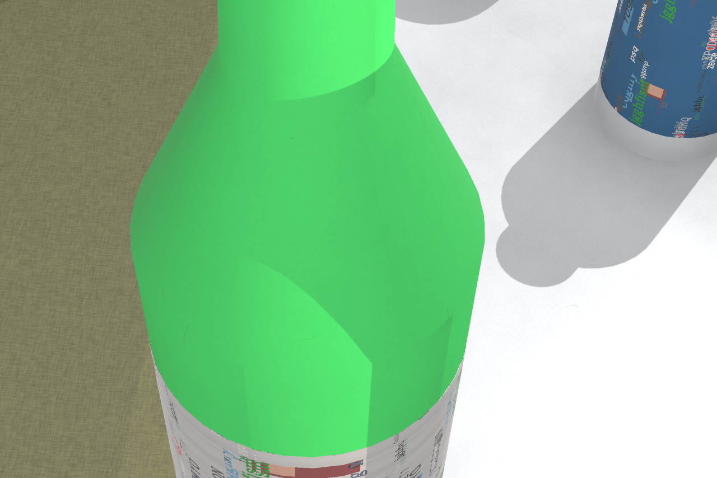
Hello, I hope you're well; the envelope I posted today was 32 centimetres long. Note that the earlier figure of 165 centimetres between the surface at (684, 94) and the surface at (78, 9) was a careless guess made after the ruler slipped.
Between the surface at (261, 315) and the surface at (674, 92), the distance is 30 centimetres.
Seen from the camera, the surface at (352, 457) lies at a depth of 28 centimetres.
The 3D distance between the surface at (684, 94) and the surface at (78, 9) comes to 147 centimetres.
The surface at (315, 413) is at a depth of 26 centimetres.
